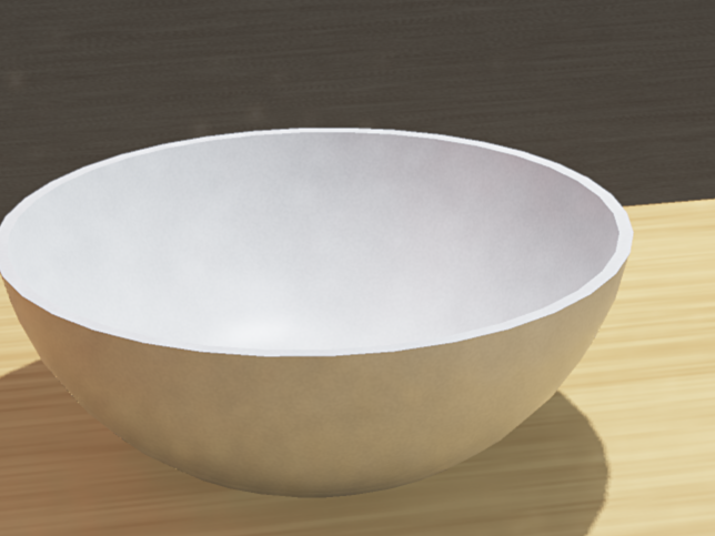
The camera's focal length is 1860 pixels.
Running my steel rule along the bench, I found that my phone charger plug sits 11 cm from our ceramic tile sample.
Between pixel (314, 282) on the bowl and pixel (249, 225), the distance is 2.3 cm.
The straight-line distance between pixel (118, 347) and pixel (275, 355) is 3.5 cm.
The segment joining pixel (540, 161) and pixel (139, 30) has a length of 279.1 cm.
